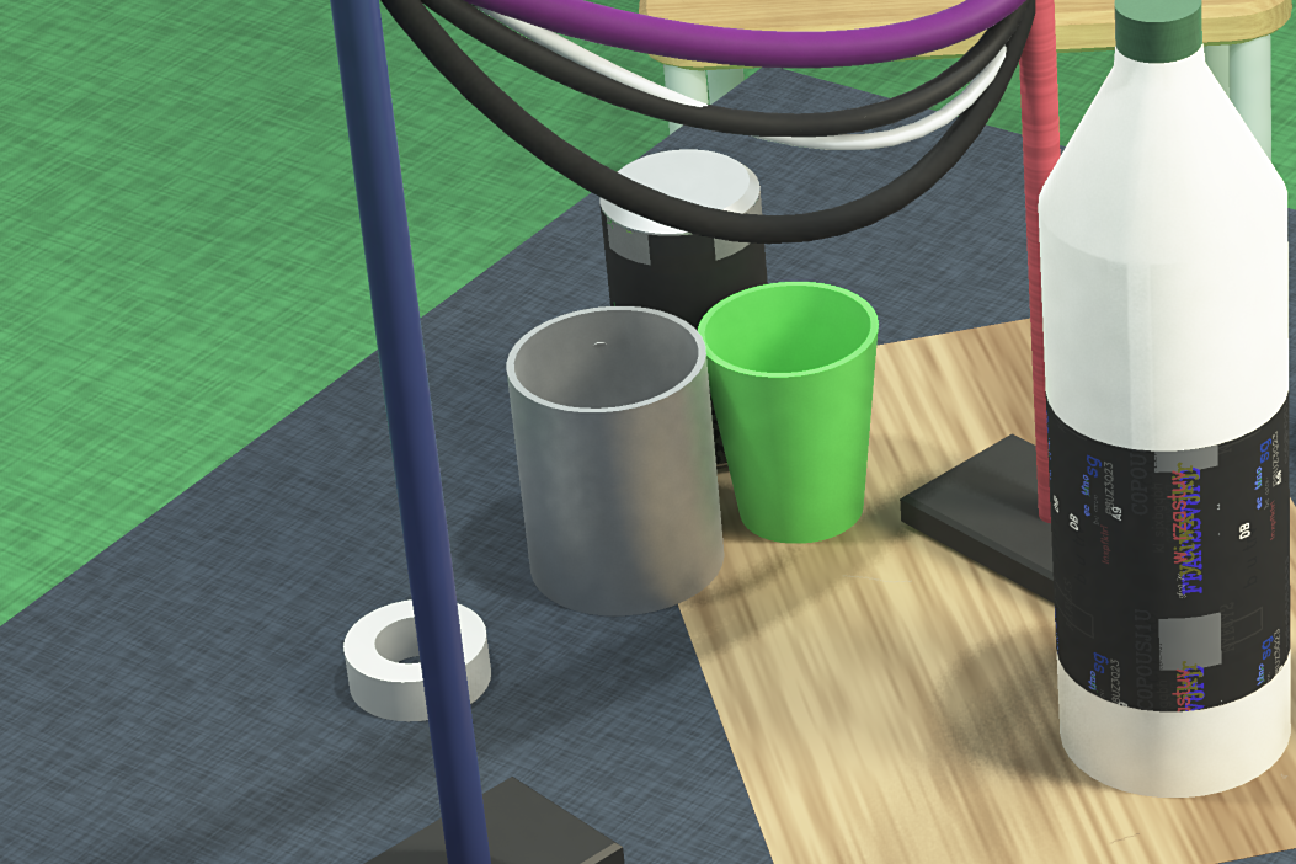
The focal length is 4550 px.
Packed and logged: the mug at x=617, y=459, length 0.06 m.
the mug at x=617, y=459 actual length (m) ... 0.06
